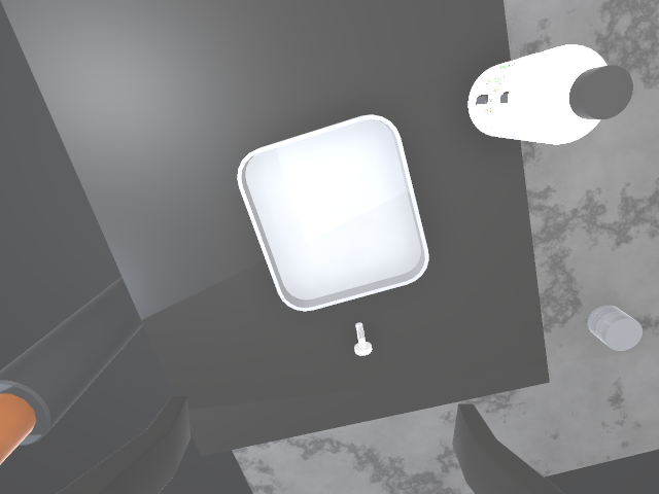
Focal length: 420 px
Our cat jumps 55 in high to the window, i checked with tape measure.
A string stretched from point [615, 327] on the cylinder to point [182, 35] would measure 20 in.
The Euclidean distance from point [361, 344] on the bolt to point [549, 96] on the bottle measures 11.6 in.
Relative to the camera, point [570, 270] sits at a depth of 17.5 in.
